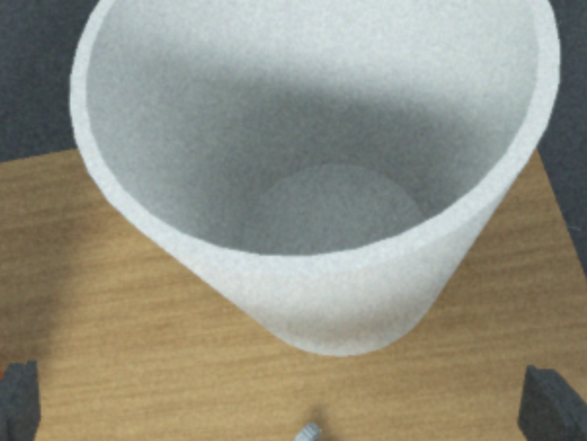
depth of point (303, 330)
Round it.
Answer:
approx. 0.16 metres
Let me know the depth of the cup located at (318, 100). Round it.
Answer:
approx. 0.2 metres
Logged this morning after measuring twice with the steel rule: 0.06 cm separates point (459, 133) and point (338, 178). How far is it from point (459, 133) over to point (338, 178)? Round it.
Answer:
That 0.06 cm doesn't fit this picture. I'd estimate 0.06 metres.
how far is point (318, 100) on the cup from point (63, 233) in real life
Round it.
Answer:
approx. 0.09 metres
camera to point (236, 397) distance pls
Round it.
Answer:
approx. 0.2 metres
